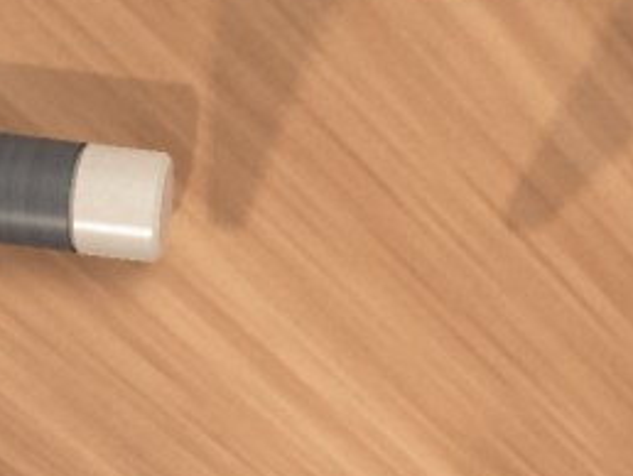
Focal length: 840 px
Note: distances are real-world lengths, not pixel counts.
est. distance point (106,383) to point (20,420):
2 centimeters
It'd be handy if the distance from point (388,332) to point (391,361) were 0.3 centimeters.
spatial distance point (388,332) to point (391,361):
0.6 centimeters
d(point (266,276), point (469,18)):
5.5 centimeters
